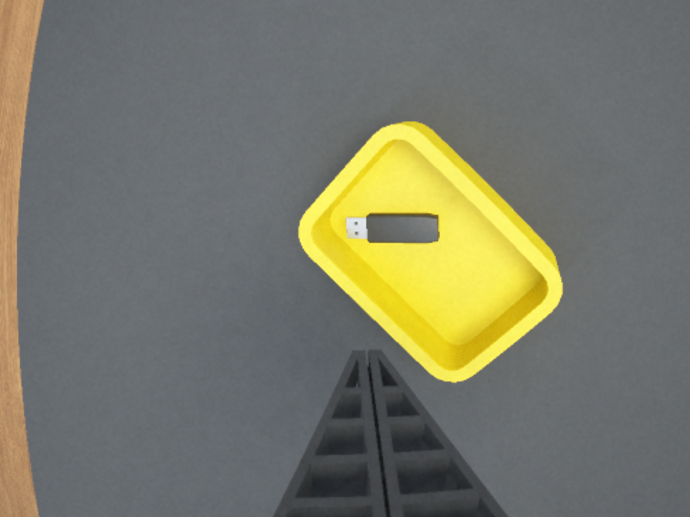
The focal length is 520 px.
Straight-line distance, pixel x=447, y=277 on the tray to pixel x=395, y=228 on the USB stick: 4 centimetres.
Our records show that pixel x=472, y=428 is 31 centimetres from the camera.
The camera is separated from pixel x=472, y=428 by 31 centimetres.
